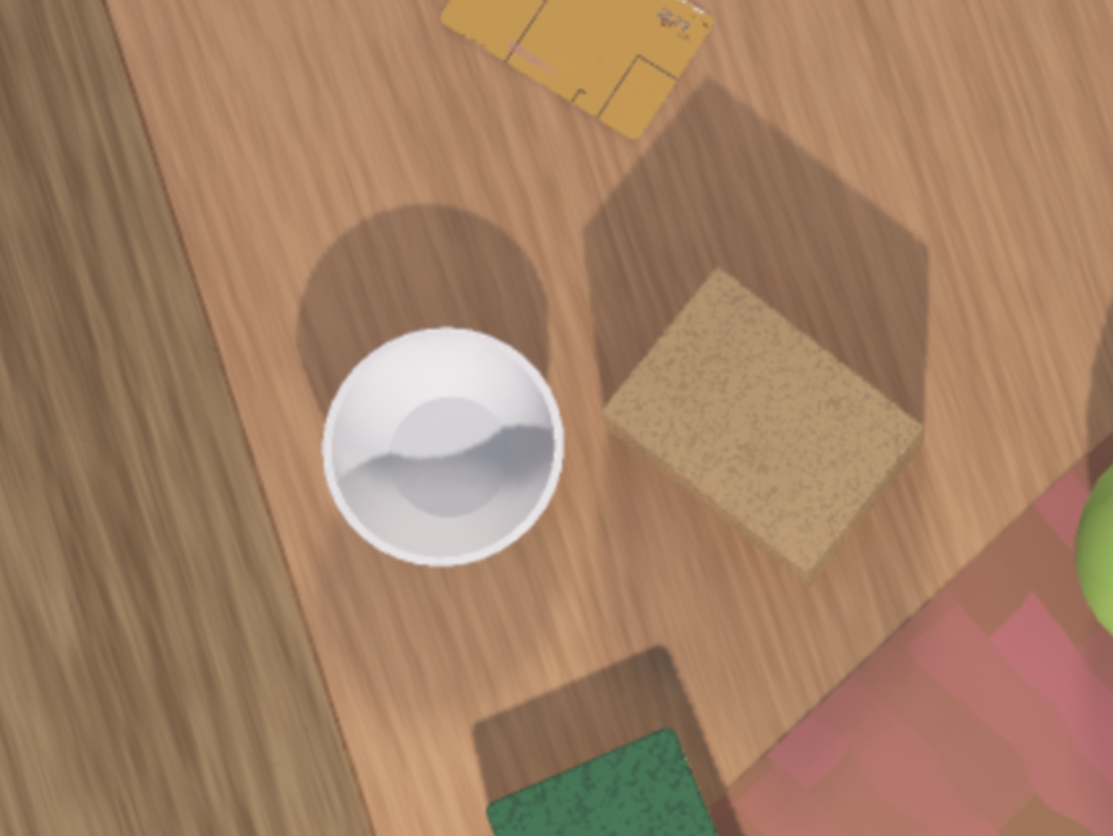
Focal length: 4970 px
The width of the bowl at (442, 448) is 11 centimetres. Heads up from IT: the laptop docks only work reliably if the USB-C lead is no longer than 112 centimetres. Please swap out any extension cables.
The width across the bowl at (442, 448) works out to 11 centimetres.
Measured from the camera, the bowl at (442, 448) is 234 centimetres away.
